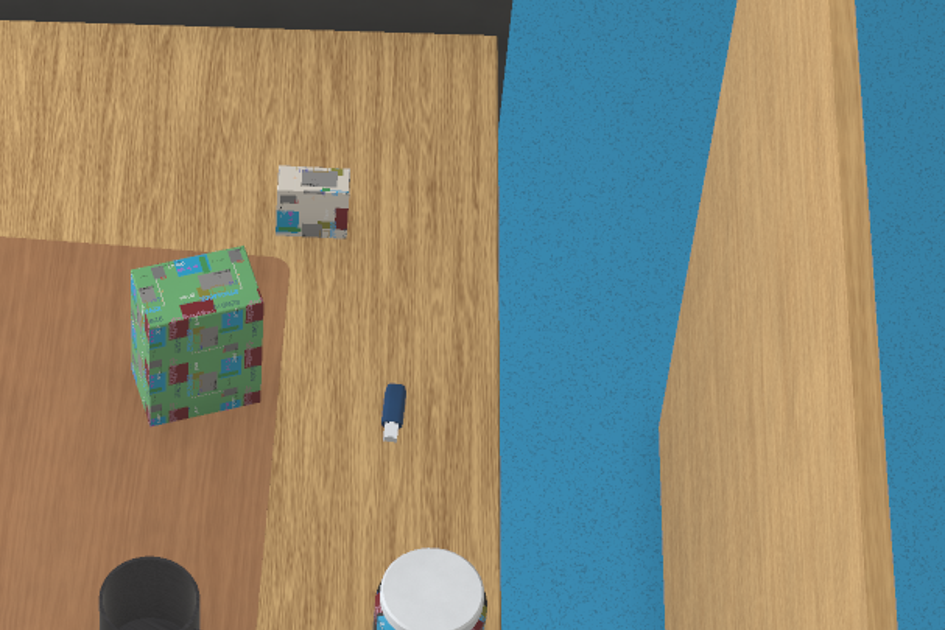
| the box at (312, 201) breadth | 0.06 m |
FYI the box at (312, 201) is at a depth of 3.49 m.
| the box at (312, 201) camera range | 3.49 m |
